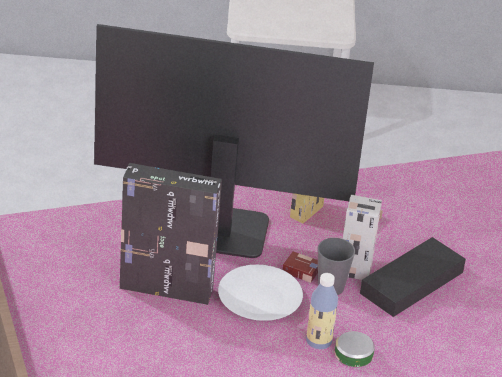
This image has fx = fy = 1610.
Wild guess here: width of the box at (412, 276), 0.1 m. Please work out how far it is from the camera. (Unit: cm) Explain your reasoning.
Physical size ~ 11.3 cm
Edge pixels: (400, 256), (425, 296)
Apparent size = sqrt((425 - 400)**2 + (296 - 256)**2) = 47 px
Distance = focal length * physical size / apparent size = 1610 * 11.3 / 47 = 387.1 cm
